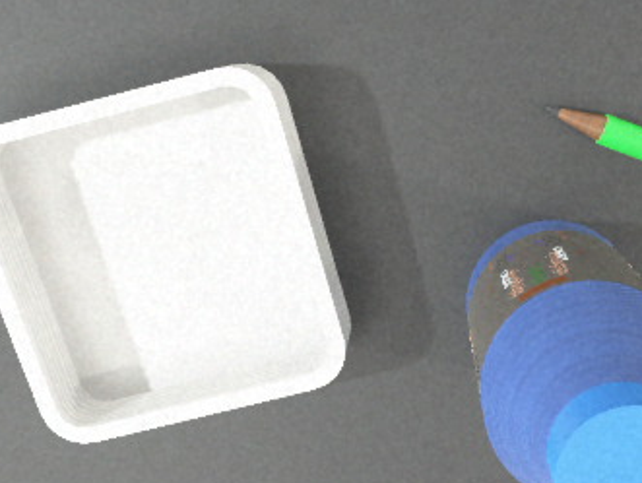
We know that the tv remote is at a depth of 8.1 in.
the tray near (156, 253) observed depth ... 12.2 in
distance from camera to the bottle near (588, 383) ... 7.7 in
